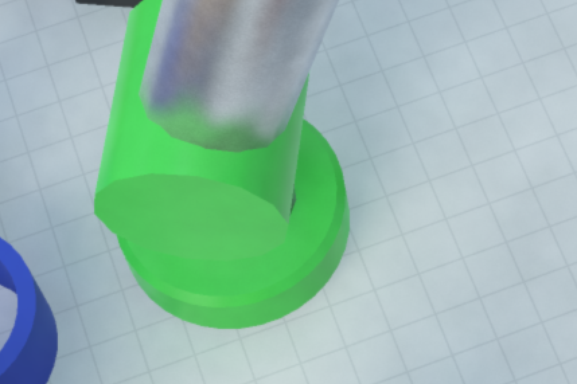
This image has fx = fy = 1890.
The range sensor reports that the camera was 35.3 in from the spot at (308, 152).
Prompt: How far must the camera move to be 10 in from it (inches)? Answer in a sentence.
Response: Going by the figure you gave, it's 25.3 in.

